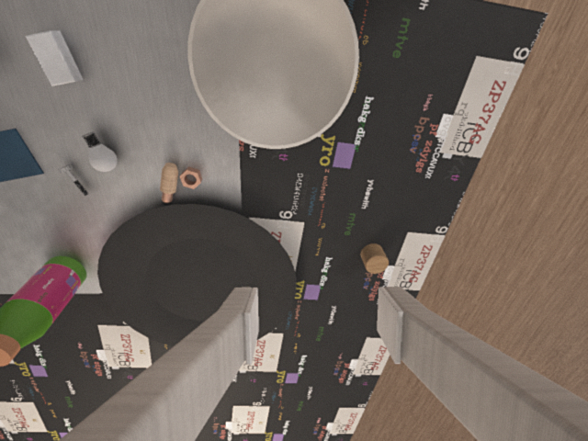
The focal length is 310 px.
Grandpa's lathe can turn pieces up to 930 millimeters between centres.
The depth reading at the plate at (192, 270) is 400 millimeters.
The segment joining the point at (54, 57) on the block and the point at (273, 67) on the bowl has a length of 184 millimeters.
